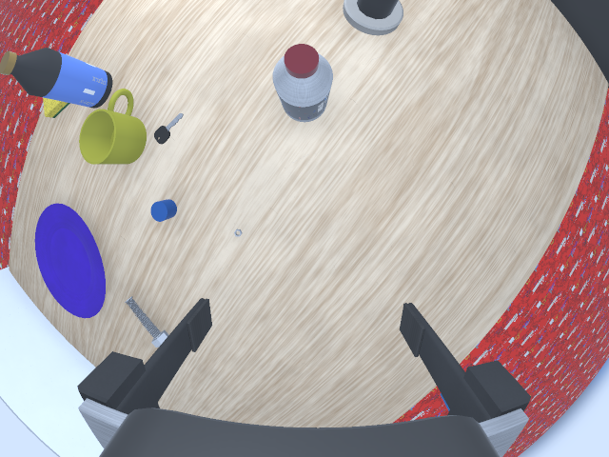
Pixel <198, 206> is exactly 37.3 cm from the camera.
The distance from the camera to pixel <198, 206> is 37.3 cm.
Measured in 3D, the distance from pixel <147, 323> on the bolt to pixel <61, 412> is 32.8 cm.
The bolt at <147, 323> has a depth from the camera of 39.6 cm.
